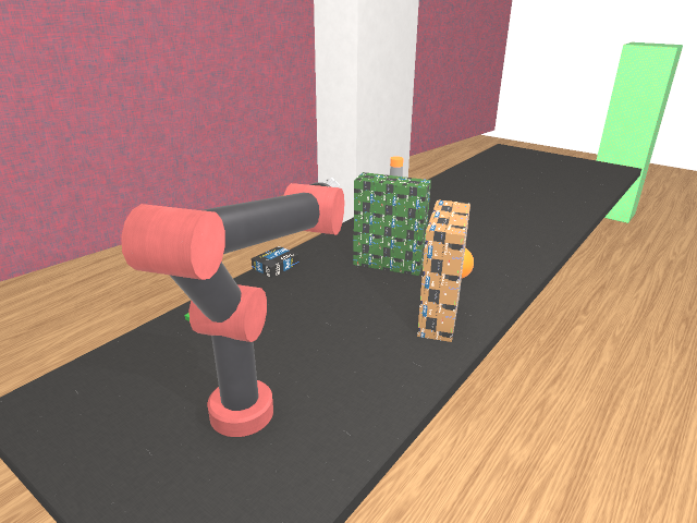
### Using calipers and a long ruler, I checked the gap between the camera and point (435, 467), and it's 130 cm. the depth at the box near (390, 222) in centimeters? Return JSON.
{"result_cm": 88.3}

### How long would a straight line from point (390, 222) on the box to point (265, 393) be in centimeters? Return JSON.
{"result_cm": 39.3}

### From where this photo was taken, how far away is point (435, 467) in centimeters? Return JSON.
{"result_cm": 130}

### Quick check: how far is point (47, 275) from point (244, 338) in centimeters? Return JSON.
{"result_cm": 200.5}

